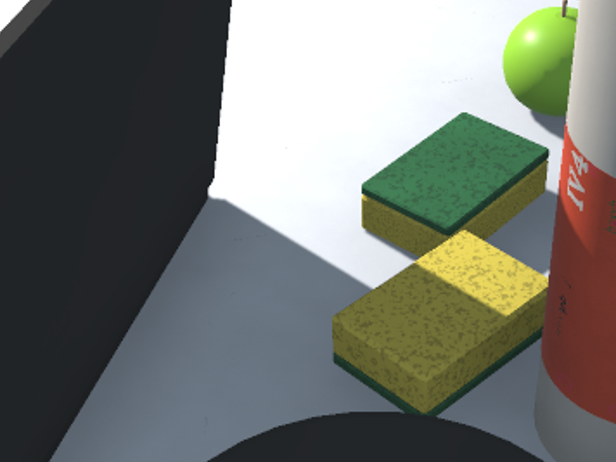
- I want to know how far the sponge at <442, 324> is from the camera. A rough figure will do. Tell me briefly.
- Approximately 0.62 meters.
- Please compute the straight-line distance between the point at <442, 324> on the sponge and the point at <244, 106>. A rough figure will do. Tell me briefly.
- I'd say 0.25 meters.
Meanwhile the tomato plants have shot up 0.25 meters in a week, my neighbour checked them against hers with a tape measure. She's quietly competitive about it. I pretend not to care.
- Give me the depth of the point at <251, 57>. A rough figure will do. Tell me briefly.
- About 0.86 meters.
